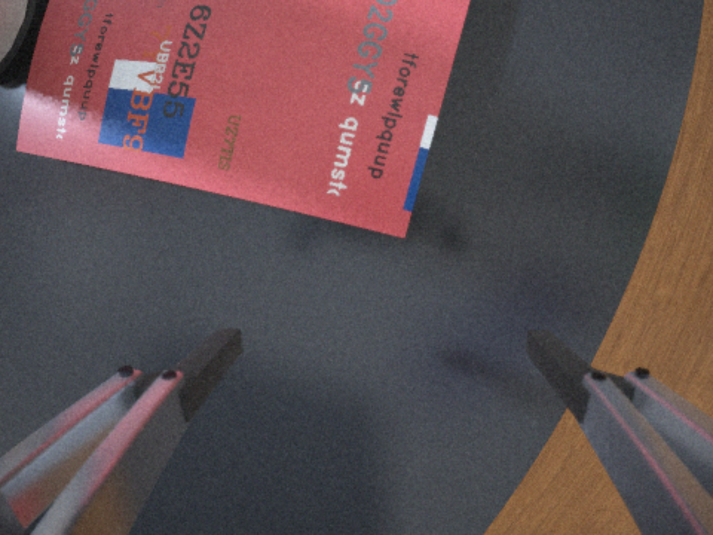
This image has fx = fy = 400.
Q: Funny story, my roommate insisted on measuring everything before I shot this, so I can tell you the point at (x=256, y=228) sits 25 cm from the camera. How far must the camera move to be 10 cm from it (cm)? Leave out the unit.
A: 15
